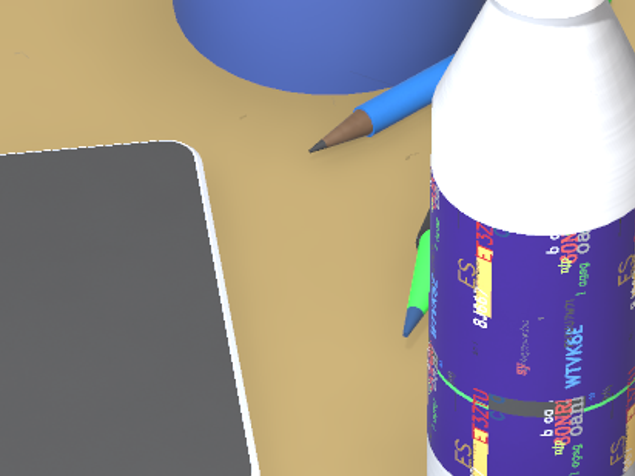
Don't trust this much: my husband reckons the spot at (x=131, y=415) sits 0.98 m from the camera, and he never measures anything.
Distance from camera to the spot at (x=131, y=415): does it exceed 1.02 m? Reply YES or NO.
YES
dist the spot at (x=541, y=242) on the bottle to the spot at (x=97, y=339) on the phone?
~0.16 m
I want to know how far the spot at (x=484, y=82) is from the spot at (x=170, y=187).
They're about 0.19 m apart.
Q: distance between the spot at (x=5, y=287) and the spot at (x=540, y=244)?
That's roughly 0.18 m.
